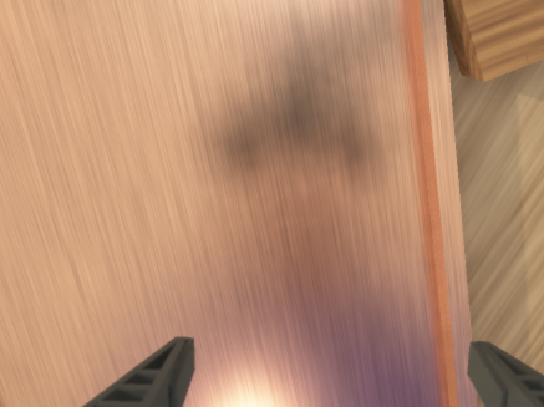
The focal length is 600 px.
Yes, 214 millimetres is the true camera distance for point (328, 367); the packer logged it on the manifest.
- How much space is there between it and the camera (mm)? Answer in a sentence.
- No need to estimate: it's 214 millimetres.
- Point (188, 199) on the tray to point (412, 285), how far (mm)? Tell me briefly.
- Straight line: 82 millimetres.
